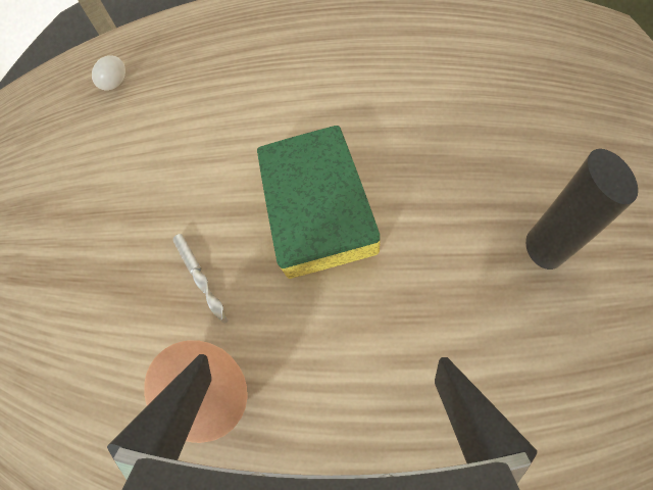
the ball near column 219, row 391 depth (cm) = 14
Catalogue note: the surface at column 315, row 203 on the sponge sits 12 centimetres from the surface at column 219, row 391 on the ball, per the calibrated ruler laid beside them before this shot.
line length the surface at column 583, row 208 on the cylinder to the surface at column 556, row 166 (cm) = 11
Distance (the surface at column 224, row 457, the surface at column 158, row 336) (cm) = 9
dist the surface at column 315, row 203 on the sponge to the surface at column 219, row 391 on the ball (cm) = 12
